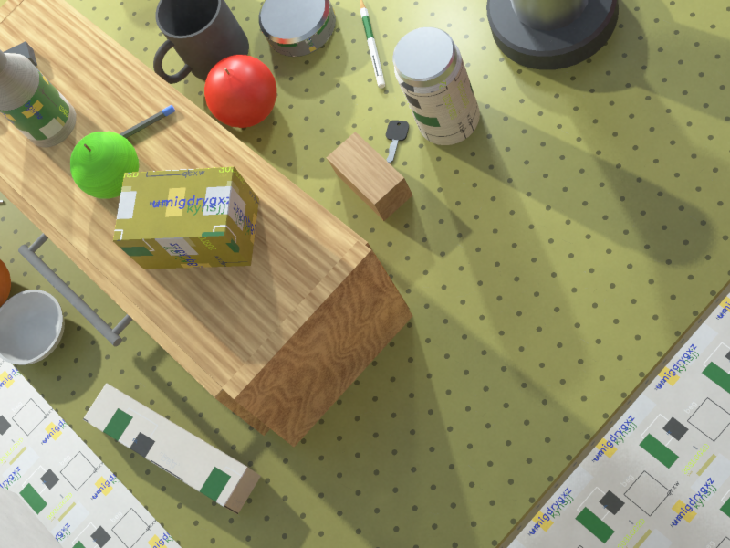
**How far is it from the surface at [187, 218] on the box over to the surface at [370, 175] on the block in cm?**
25.7 centimeters

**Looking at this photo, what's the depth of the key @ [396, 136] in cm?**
127.4 centimeters

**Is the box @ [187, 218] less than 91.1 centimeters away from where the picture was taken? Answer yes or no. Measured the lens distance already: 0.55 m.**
yes

